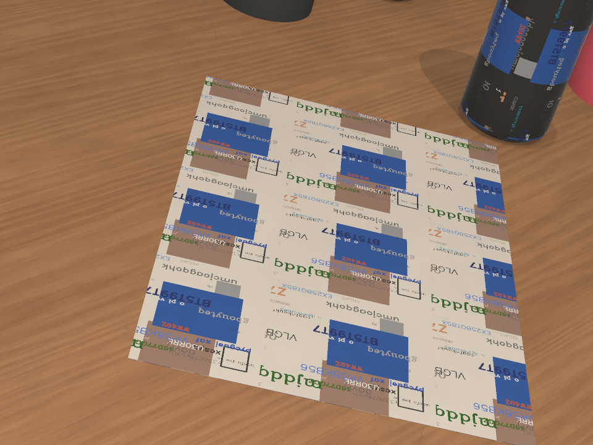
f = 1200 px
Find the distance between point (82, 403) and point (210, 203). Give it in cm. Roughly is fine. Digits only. 19
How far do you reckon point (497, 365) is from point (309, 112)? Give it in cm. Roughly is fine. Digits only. 25
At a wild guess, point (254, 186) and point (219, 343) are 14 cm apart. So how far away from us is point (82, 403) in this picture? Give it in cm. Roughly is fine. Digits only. 56
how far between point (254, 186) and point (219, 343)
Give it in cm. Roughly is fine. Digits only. 15
